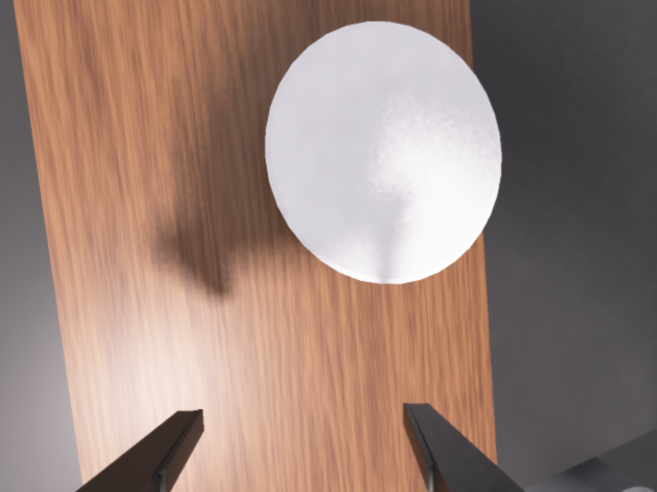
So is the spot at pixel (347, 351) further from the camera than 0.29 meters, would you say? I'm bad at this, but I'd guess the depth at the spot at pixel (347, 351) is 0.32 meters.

Nope

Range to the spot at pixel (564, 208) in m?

The camera is 0.28 meters from the spot at pixel (564, 208).

